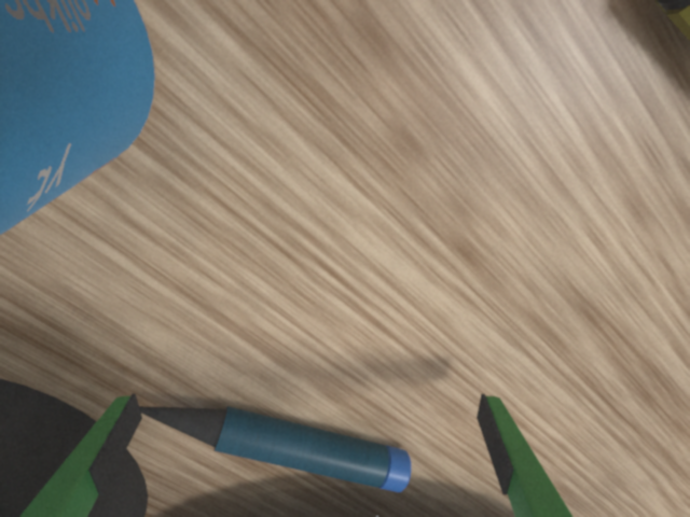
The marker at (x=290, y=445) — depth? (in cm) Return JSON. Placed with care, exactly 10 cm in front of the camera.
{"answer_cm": 10}
